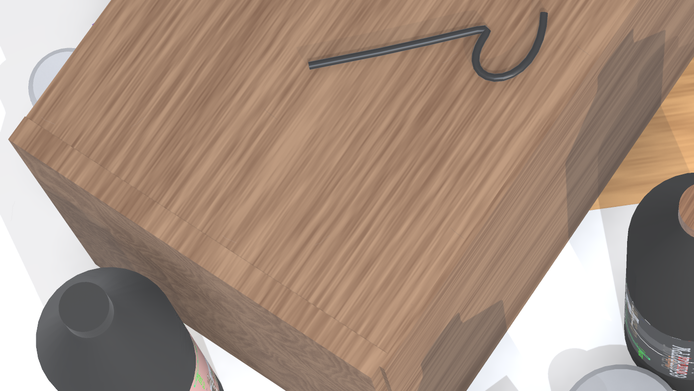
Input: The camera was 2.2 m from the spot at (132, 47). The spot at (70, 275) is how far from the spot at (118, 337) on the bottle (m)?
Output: 0.41 m
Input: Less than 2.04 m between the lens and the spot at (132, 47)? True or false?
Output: False
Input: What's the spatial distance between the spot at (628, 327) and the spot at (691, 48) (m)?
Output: I get 0.28 m.
